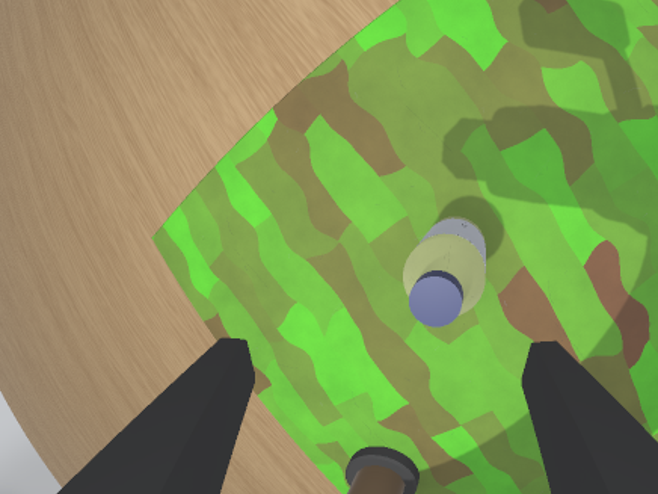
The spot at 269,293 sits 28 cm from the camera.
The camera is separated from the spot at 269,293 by 28 cm.
